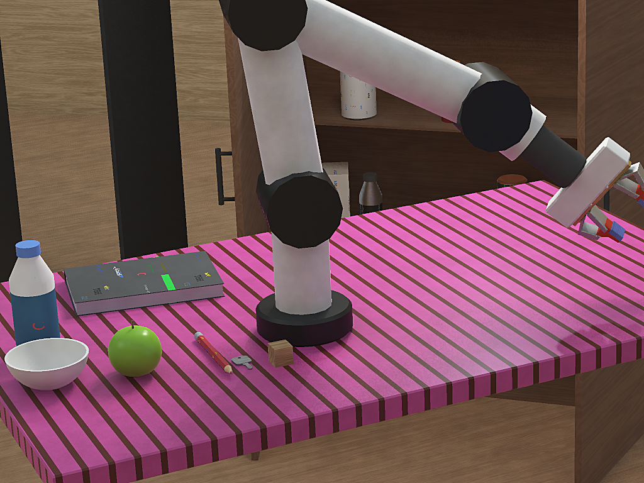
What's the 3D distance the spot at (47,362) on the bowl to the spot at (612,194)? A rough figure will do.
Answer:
1.3 m
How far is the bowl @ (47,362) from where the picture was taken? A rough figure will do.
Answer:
2.1 m
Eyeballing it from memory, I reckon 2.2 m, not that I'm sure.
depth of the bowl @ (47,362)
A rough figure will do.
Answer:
2.1 m
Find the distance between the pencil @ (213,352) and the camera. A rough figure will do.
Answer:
2.1 m
